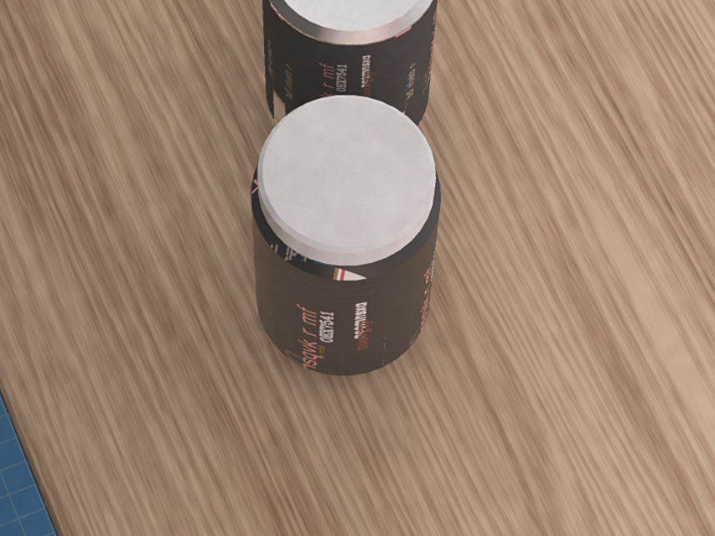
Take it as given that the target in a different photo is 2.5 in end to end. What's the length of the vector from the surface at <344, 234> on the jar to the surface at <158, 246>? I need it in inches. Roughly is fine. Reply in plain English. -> It comes to 6 in.
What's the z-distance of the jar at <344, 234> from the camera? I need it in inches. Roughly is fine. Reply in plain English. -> 35 in, roughly.
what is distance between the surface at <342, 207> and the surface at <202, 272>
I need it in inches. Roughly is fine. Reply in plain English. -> Close to 6 in.
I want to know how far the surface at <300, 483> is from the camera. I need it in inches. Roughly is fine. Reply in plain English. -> 38 in.
